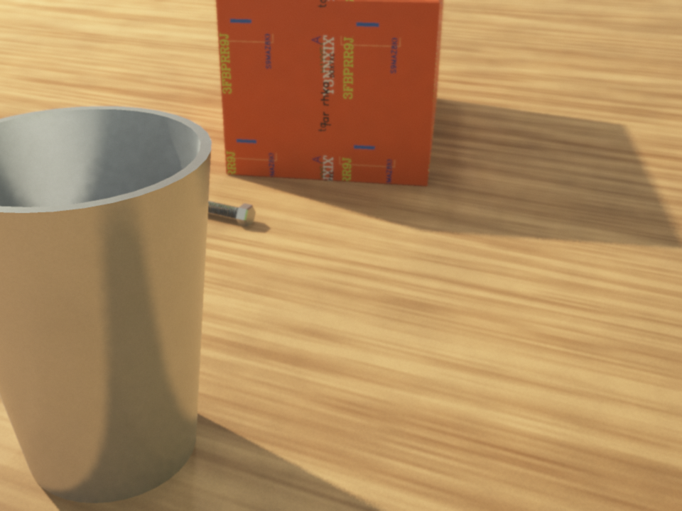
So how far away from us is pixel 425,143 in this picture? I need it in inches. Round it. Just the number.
17

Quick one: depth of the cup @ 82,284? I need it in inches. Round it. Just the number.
7

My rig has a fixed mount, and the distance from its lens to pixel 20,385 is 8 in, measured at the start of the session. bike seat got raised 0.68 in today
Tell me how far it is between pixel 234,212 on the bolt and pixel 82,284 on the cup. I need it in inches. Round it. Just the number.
8

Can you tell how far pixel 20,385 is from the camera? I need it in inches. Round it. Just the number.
8

